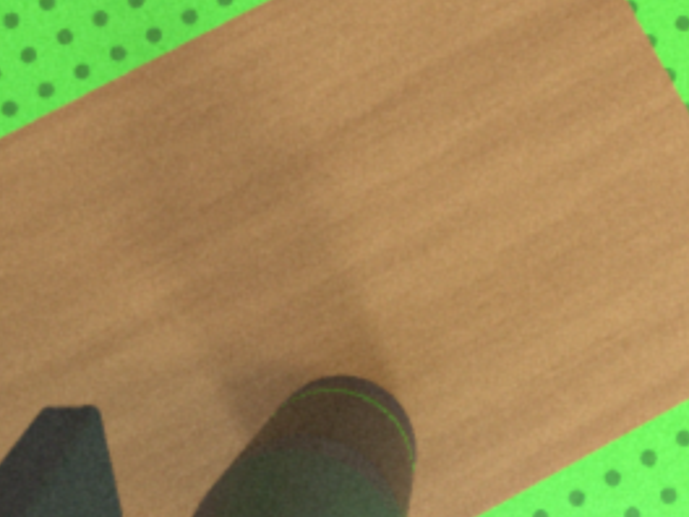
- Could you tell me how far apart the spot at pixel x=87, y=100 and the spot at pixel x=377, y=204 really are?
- approximately 11.4cm
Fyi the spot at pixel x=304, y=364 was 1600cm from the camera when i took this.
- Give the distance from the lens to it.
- About 28.9cm, going by the photo. Is 1600cm a typo?
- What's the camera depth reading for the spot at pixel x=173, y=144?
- approximately 29cm
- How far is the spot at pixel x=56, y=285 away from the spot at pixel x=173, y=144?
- approximately 6.6cm
